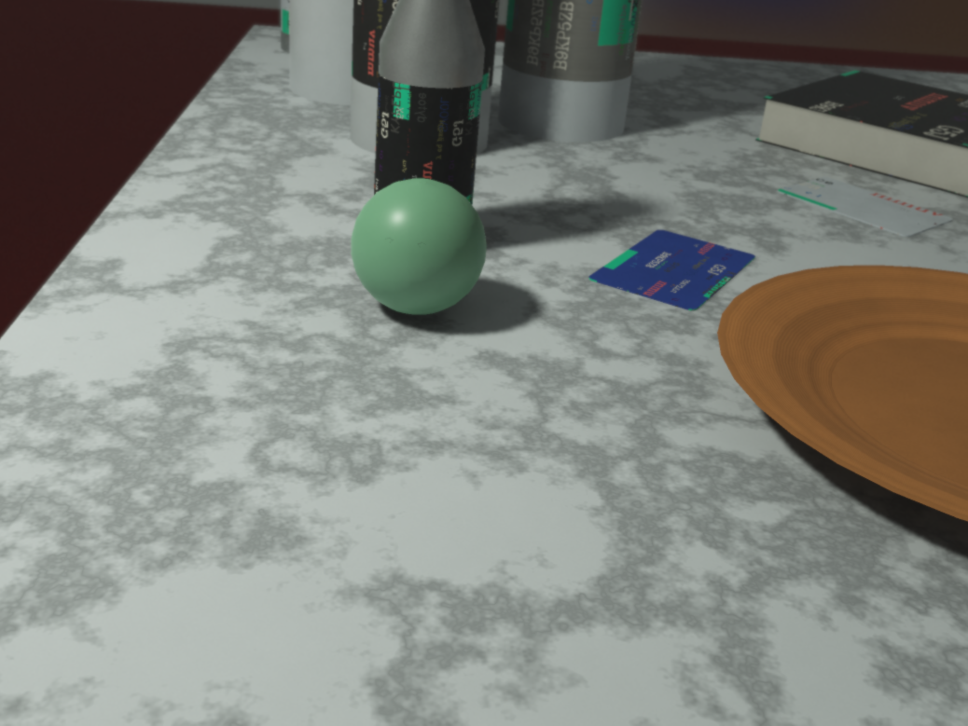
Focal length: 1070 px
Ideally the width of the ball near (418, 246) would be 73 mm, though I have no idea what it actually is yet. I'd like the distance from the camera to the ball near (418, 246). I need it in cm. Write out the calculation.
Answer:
Real size: about 5.5 cm
Opposite edges: (370, 198), (466, 294)
Size in the image = sqrt((466 - 370)^2 + (294 - 198)^2) = 136 px
Distance = focal length * real size / size in the image = 1070 * 5.5 / 136 = 43.3 cm
